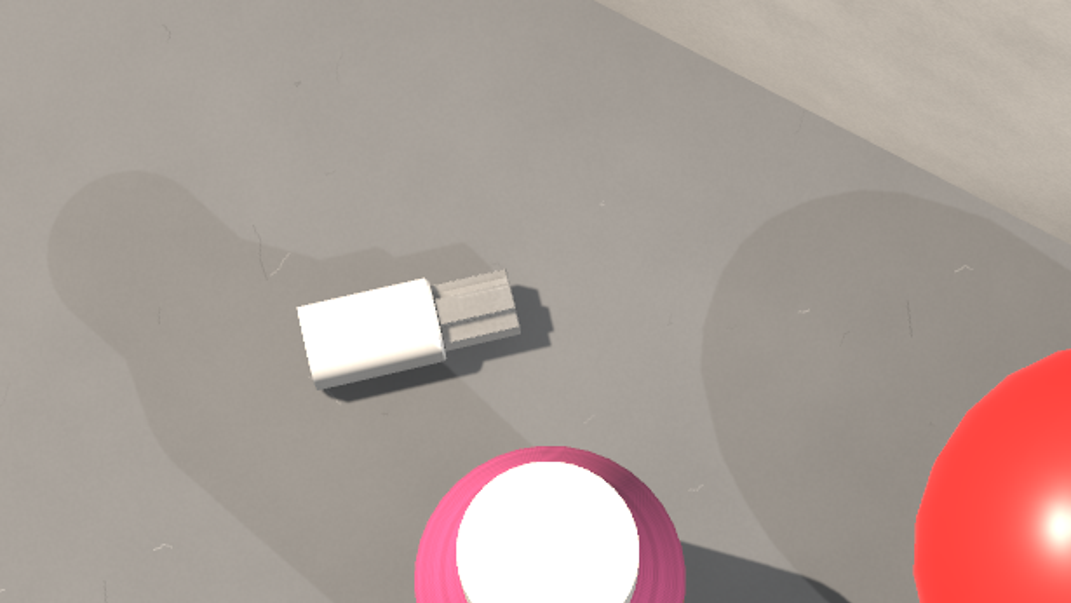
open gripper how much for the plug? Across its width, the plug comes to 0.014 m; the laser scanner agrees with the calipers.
0.014 m
